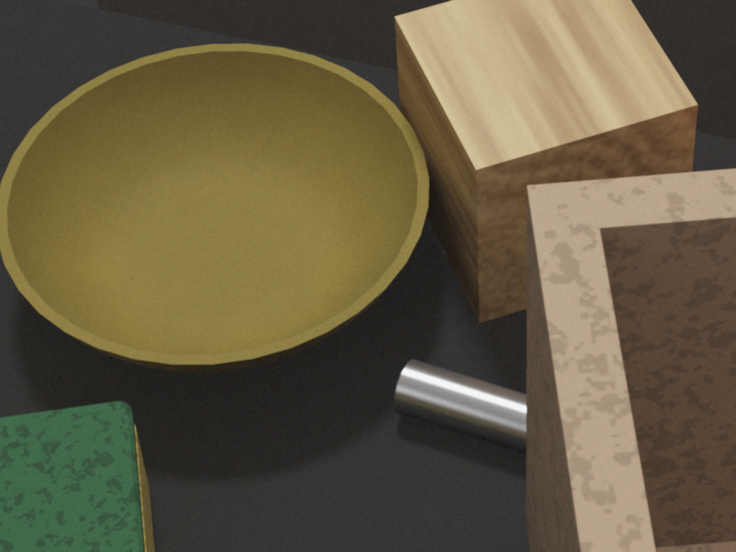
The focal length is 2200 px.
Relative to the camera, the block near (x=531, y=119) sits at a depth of 54 cm.
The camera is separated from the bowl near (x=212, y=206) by 60 cm.
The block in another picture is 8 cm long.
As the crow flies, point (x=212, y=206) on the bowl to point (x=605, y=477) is 23 cm.
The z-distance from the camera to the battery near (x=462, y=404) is 54 cm.
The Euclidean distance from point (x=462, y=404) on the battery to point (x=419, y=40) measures 9 cm.
